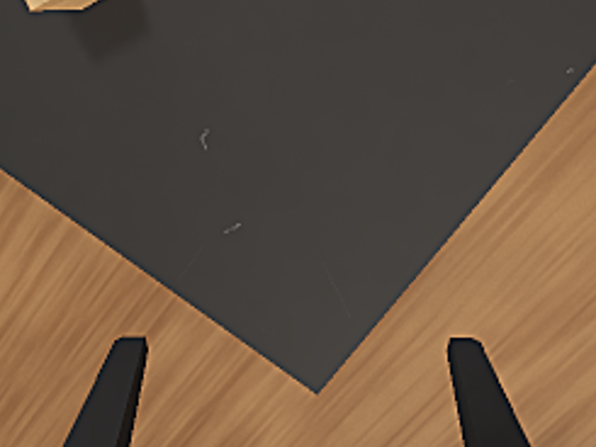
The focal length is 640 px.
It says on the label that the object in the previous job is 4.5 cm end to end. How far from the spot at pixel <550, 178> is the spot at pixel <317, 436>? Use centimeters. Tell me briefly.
Around 15 cm.
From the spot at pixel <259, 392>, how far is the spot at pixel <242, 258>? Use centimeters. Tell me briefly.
approx 6.4 cm
